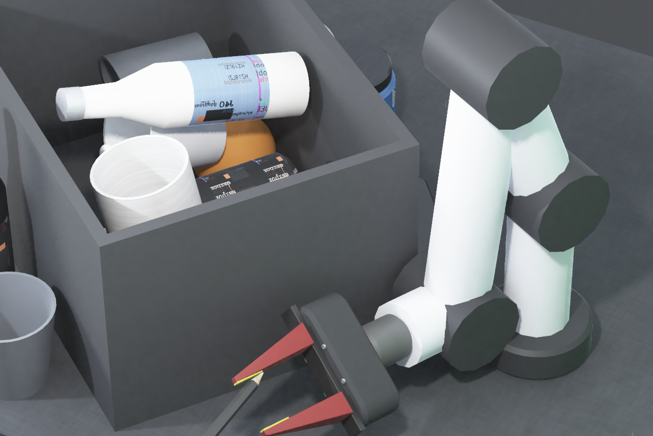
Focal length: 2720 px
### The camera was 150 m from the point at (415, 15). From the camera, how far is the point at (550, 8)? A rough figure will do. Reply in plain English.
Approximately 4.3 m.

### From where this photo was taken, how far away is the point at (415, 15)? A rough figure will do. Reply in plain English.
That 150 m doesn't fit this picture. I'd estimate 2.9 m.

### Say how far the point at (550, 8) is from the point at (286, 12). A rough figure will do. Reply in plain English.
I get 1.8 m.

